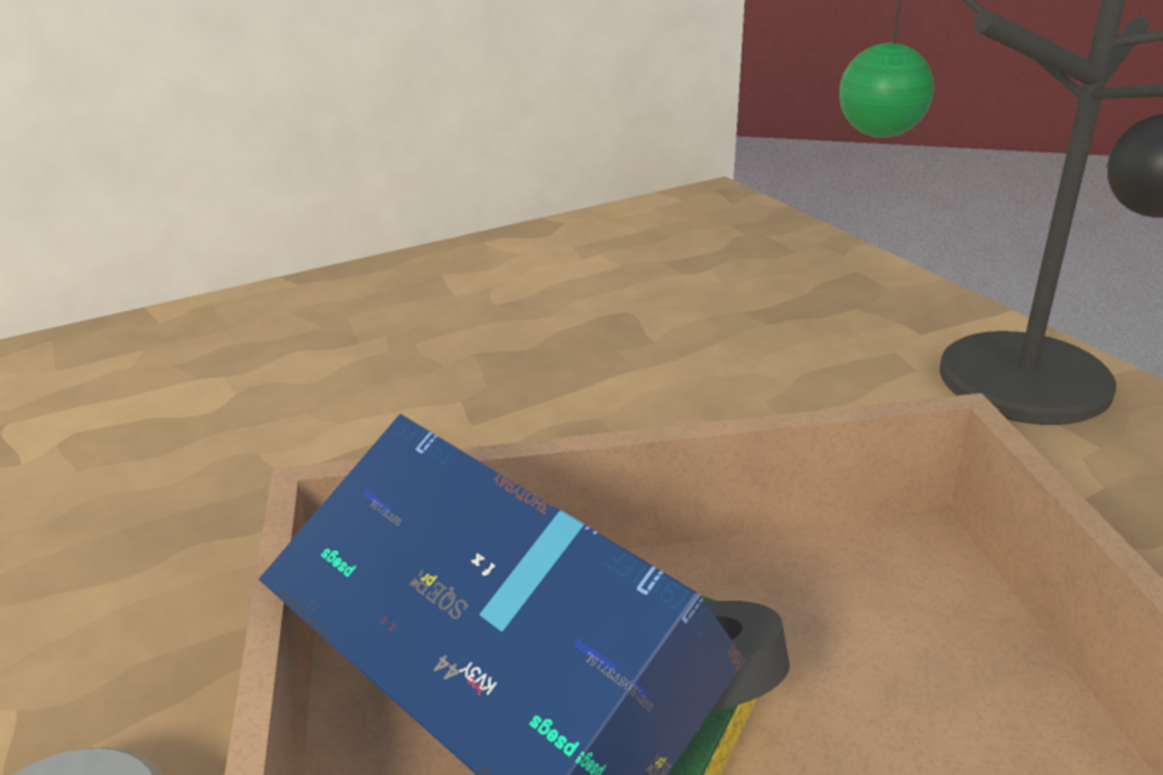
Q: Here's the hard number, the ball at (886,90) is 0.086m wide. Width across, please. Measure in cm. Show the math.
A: Physical size: about 8.6 cm, as given
So the width is 8.6 cm.
